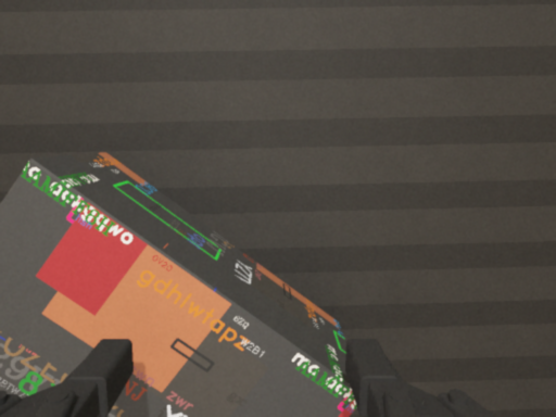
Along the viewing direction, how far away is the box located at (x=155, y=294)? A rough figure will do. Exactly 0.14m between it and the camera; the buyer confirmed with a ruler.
0.14m
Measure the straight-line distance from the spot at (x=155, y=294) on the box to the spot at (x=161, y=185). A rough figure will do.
0.07m
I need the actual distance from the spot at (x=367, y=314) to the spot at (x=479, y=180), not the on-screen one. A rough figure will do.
0.09m
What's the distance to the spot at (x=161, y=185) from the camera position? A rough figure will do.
0.2m
